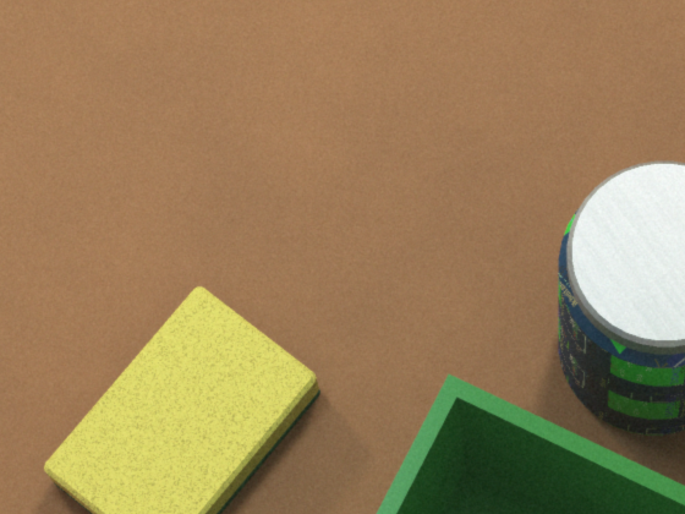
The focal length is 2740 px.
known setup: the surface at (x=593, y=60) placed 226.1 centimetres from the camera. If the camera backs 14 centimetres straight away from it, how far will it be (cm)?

240.1 centimetres

